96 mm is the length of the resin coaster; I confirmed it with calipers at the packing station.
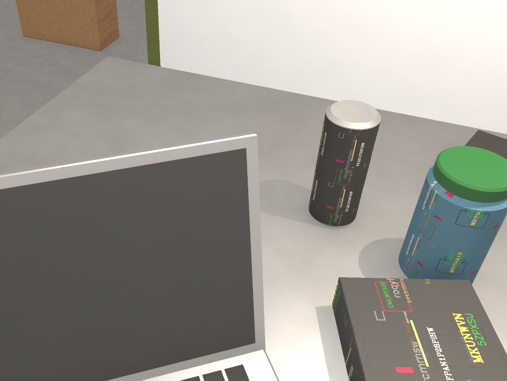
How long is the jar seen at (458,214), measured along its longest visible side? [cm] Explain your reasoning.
Depth ≈ 47.7 cm
Edge pixels: (438, 279), (483, 149)
Size in the image = sqrt((483 - 438)^2 + (279 - 149)^2) = 138 px
Focal length ≈ 530 px
Actual size = depth * size in the image / focal length = 47.7 * 138 / 530 = 12.4 cm
